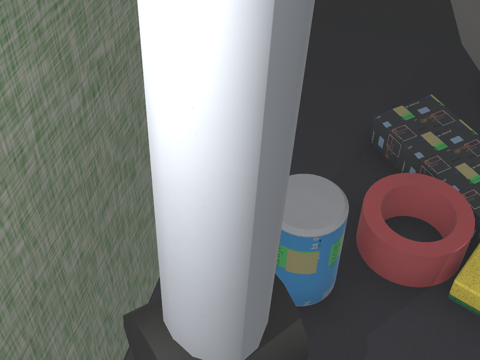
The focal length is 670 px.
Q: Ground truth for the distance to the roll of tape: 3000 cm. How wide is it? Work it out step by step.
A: 3000 cm can't be right, so I'll go by the picture.
Distance from the camera ≈ 64.7 cm
Opposite edges: (361, 208), (465, 251)
Size in pixels = √((465 − 361)² + (251 − 208)²) = 113 px
True size = distance from the camera × size in pixels / focal length = 64.7 × 113 / 670 = 10.9 cm
